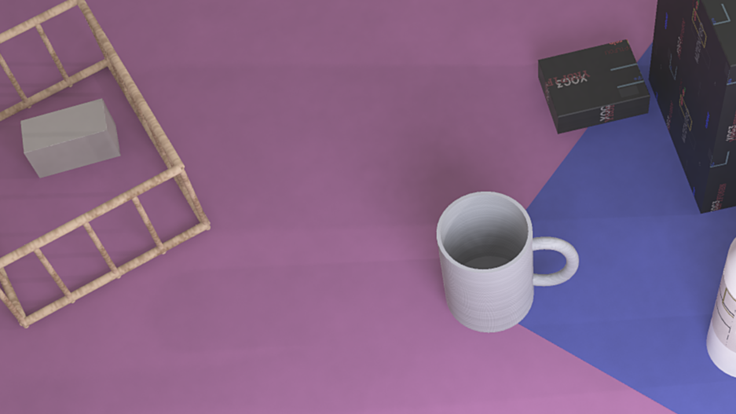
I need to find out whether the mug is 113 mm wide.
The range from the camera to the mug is 1029 mm.
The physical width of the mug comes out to 93 mm.
